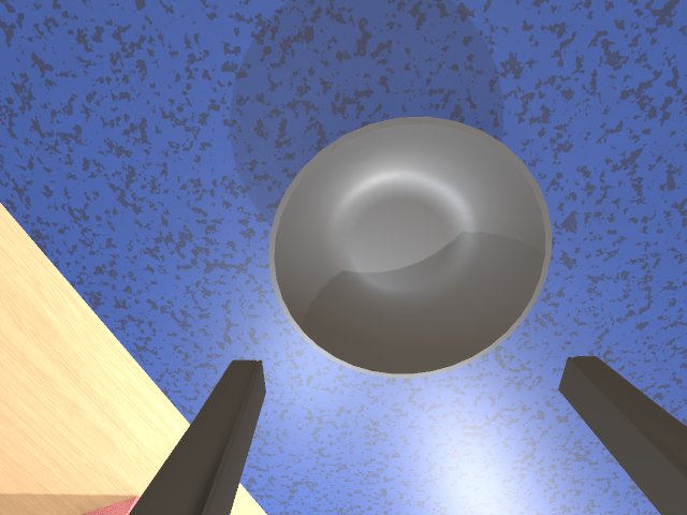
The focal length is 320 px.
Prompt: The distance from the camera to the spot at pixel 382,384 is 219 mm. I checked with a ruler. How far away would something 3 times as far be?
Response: That comes to 657 mm.

